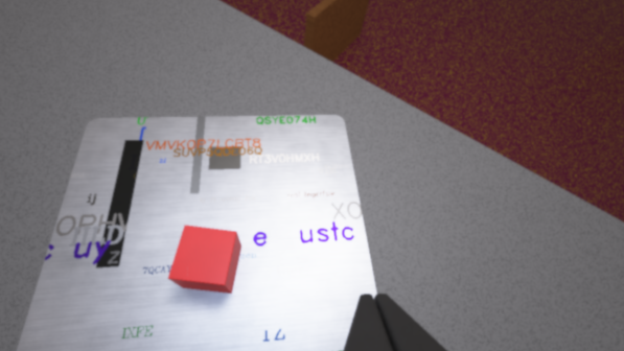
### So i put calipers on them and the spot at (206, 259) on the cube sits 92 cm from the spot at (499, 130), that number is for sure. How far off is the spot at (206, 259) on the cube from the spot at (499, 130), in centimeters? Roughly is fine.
It's 92 cm.

